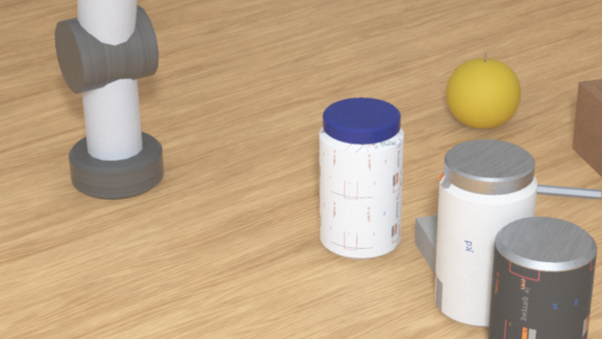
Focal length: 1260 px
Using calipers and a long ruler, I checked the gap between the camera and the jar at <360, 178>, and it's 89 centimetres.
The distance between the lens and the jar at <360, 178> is 89 centimetres.
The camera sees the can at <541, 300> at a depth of 76.1 centimetres.
